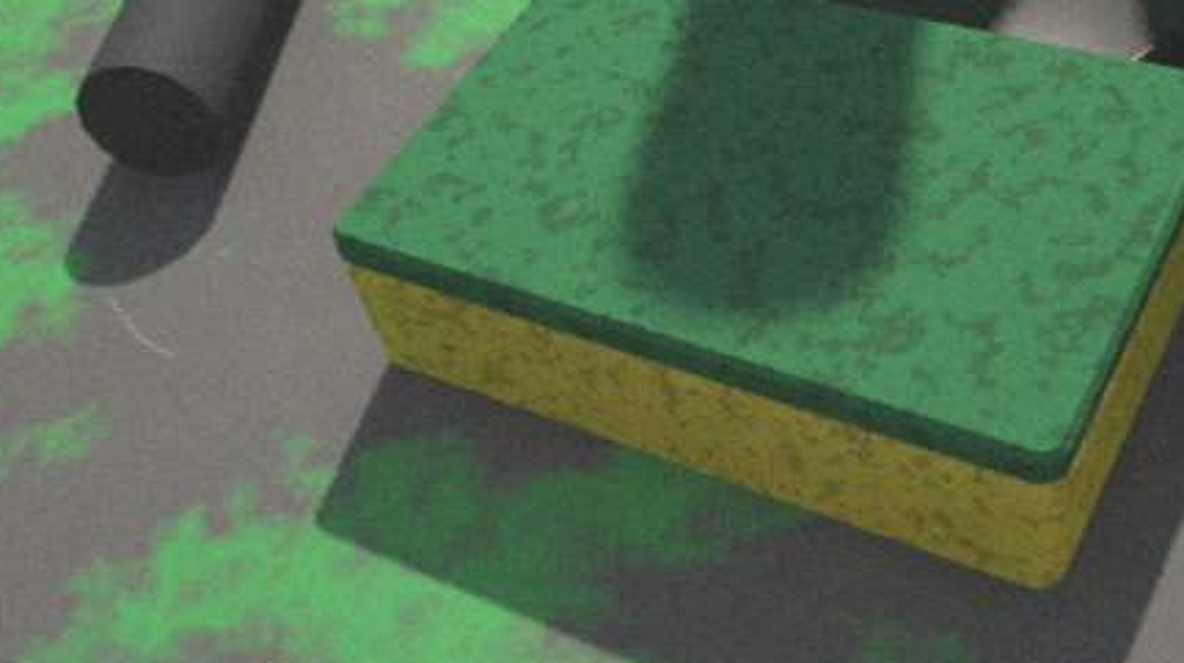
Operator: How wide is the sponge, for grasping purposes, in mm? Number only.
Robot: 72
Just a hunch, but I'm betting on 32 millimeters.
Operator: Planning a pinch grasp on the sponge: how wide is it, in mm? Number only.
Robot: 72
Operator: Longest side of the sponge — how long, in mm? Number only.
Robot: 106
